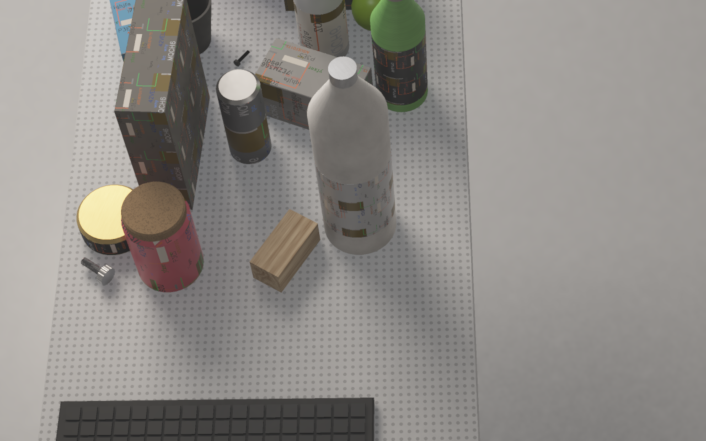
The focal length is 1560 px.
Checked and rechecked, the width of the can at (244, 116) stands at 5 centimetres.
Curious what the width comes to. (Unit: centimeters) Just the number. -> 5
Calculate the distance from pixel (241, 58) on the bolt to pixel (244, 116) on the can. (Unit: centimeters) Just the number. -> 18
